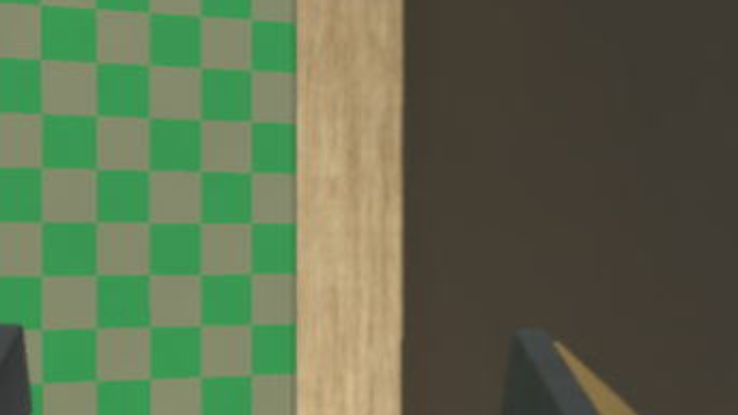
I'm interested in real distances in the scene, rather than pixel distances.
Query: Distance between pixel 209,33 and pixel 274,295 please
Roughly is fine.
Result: Roughly 6 centimeters
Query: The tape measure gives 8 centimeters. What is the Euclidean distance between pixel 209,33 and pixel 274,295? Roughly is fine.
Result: 8 centimeters
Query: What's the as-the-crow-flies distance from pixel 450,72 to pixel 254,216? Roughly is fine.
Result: Roughly 95 centimeters
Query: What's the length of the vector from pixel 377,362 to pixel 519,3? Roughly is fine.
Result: Roughly 57 centimeters
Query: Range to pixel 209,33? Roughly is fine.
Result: Roughly 24 centimeters
